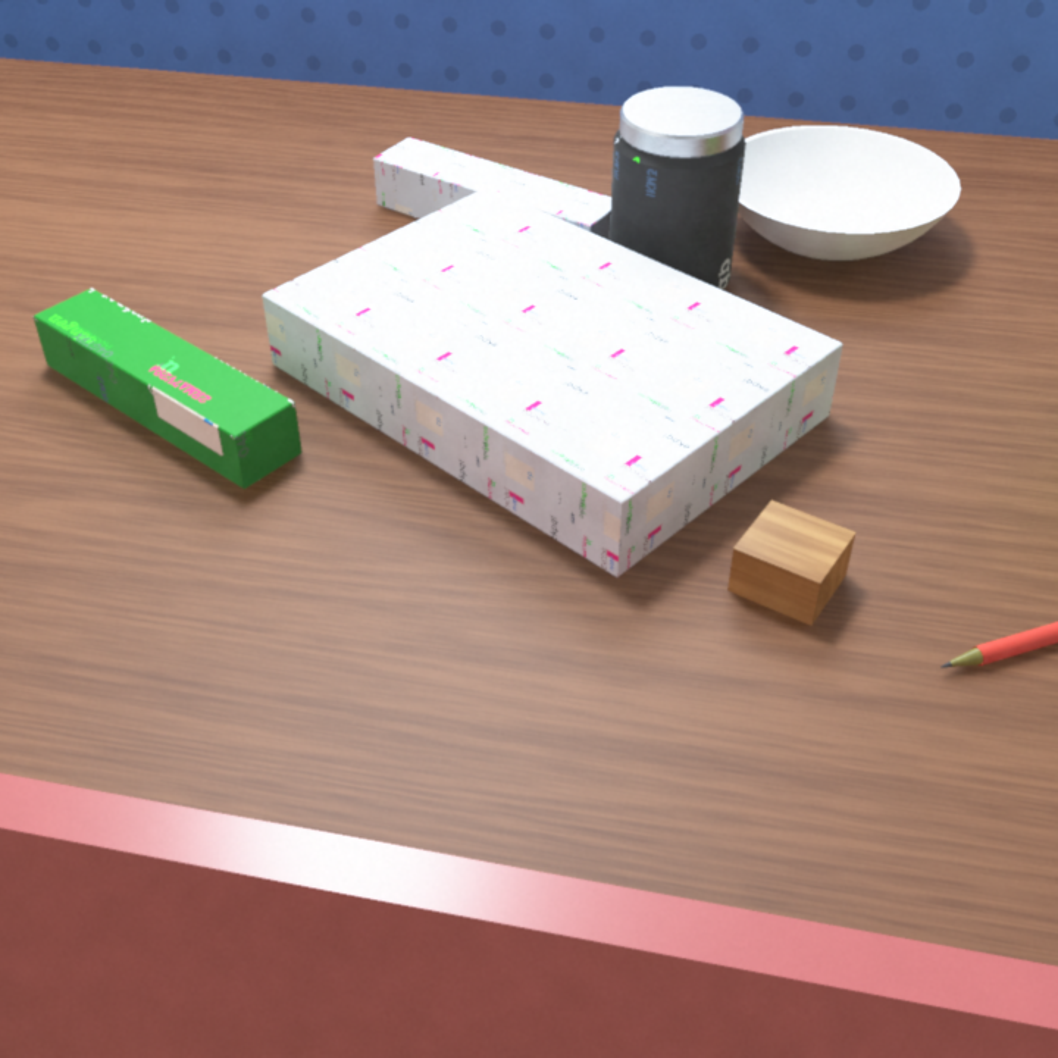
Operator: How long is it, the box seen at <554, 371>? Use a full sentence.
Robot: The overall length of the box seen at <554, 371> works out to 30 centimeters.
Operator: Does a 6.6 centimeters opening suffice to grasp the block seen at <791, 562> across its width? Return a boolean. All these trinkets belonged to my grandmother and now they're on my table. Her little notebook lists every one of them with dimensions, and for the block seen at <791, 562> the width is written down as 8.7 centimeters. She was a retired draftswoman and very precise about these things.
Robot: false
